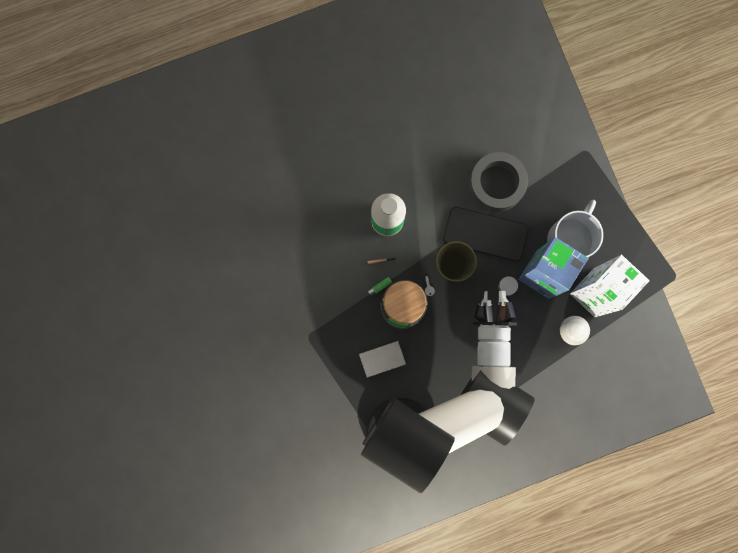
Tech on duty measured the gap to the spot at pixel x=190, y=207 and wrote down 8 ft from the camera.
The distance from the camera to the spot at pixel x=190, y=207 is 8 ft.
